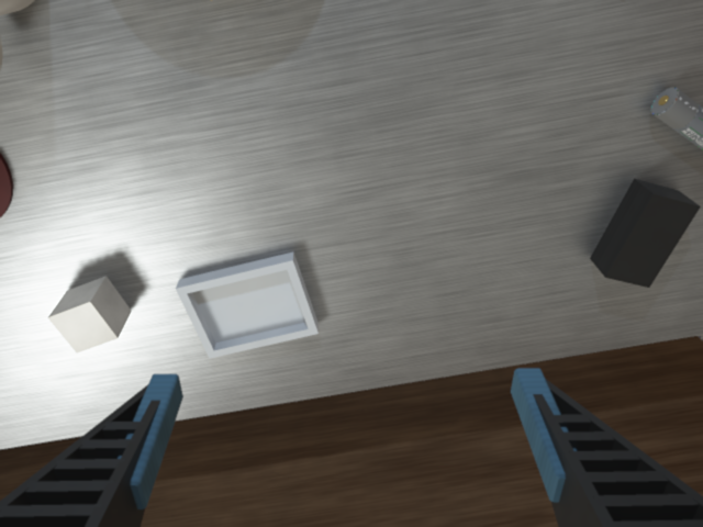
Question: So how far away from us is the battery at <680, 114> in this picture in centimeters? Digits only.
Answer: 38.1

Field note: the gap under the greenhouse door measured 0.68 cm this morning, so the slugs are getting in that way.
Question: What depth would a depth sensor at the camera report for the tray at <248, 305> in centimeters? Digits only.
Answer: 46.3

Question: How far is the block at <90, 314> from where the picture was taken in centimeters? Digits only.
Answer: 42

